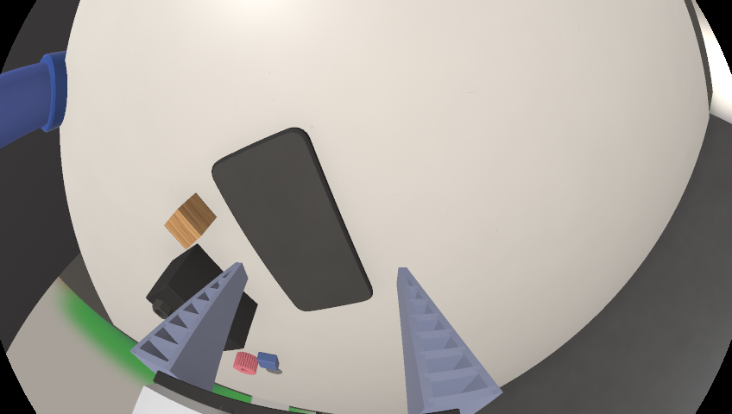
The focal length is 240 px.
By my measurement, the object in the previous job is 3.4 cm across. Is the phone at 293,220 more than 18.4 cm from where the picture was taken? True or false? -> False
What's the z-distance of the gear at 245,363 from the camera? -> 25.1 cm
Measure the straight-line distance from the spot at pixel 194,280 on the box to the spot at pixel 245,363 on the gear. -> 18.4 cm
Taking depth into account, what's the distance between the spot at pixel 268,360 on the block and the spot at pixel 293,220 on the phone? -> 23 cm
